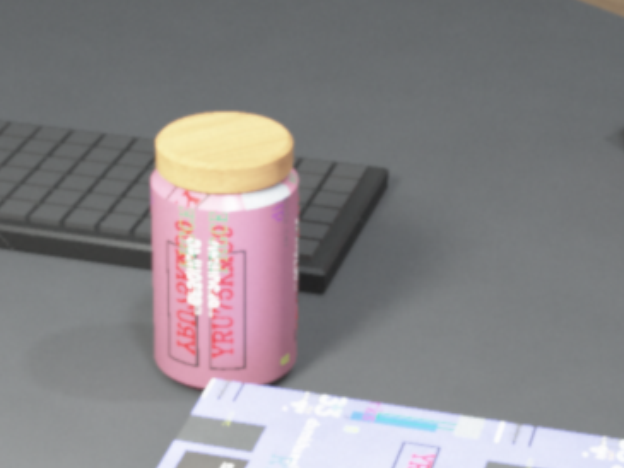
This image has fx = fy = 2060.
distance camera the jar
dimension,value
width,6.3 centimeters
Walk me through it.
Real span = 6.3 cm (your figure)
Edge pixels: (153, 252), (296, 252)
Span in pixels = 296 - 153 = 143 px
Depth = focal length * real span / span in pixels = 2060 * 6.3 / 143 = 90.8 cm
